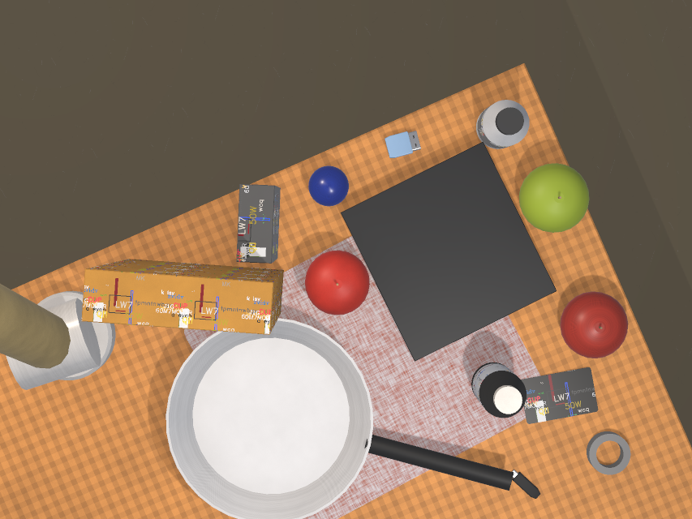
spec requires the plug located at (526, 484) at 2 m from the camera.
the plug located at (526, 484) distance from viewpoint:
1.73 m
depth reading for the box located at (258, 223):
1.56 m
